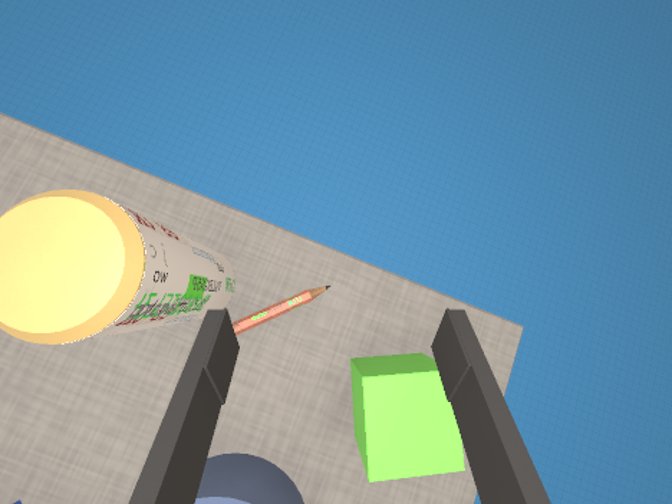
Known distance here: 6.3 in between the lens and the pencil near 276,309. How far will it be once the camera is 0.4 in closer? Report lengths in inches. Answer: 5.9 in
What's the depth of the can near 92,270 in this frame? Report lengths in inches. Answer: around 2.8 in
